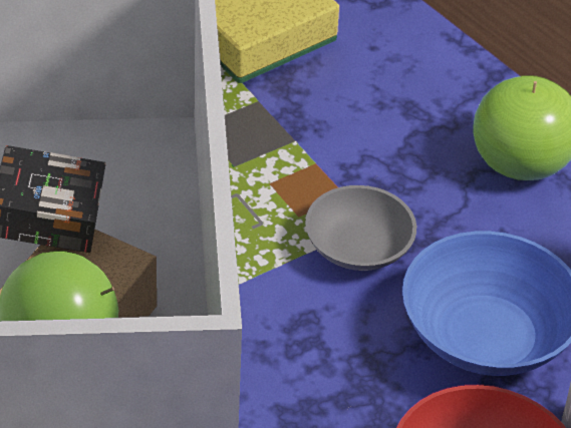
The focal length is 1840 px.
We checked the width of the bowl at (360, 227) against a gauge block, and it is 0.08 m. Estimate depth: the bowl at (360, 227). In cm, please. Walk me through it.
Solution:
Actual size = 8.0 cm (your figure)
Endpoints: (306, 228), (415, 228)
Size in pixels = 415 − 306 = 109 px
Distance = focal length × actual size / size in pixels = 1840 × 8.0 / 109 = 135.0 cm
